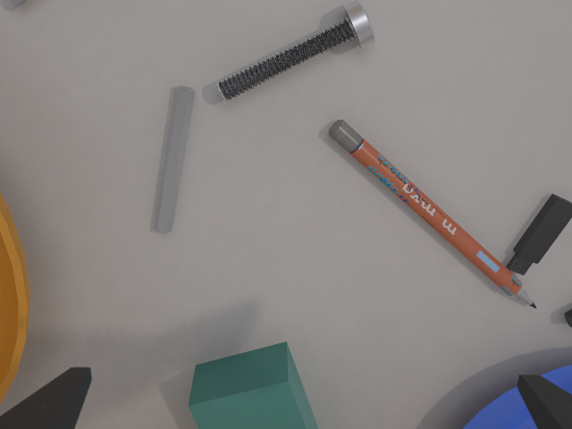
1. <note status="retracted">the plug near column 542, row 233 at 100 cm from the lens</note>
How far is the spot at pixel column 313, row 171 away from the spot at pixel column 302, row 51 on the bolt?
4.8 cm
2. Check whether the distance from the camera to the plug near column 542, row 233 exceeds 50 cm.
no
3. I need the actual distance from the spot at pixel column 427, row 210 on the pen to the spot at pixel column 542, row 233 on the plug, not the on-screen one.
4.7 cm
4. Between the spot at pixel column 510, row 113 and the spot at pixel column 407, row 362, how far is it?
11.5 cm
